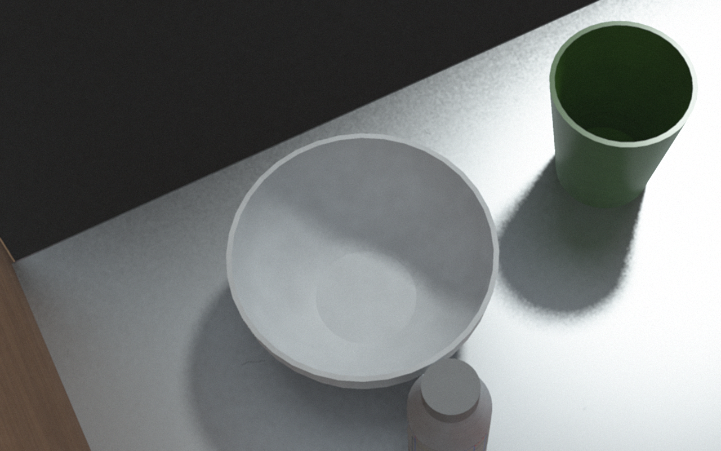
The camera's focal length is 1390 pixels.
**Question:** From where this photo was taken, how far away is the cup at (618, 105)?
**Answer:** 85 centimetres

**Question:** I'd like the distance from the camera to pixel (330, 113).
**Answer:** 122.2 centimetres

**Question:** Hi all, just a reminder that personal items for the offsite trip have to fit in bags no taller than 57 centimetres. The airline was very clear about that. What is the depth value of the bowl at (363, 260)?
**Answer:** 83.7 centimetres

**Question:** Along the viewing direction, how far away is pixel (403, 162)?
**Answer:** 81.4 centimetres

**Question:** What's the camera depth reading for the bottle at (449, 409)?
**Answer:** 69.4 centimetres

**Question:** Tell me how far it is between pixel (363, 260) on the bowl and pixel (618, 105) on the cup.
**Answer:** 18.3 centimetres

